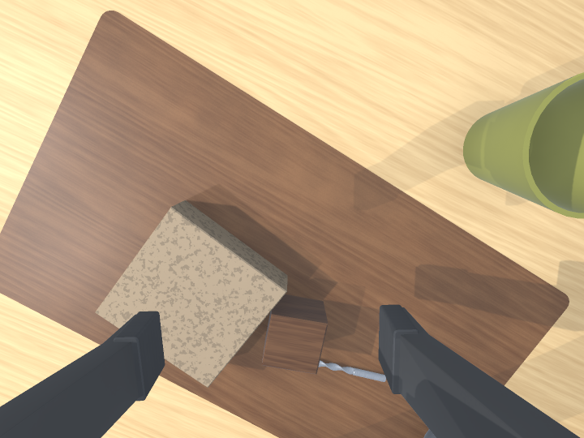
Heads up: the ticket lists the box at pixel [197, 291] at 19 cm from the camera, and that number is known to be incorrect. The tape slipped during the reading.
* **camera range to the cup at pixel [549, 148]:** 24.3 cm.
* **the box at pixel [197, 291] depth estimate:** 24.5 cm.
